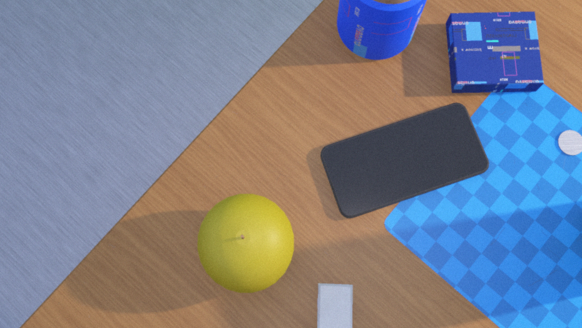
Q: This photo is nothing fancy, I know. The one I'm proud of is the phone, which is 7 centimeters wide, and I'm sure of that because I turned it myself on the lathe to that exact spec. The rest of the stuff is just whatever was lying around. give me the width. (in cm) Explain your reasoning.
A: True span ≈ 7.0 cm (from the question)
Answer: 7.0 cm
